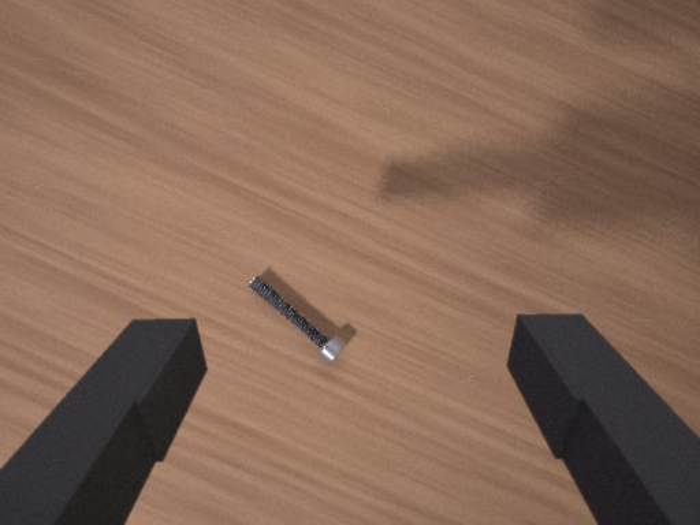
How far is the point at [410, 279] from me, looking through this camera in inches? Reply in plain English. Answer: About 8 inches.
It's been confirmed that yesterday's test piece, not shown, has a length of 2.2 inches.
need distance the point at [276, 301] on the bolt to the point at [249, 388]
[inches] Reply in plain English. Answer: Somewhere around 2 inches.
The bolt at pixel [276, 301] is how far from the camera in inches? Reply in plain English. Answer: 7 inches or so.
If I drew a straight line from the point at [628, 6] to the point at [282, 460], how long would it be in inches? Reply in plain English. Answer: The distance is about 12 inches.
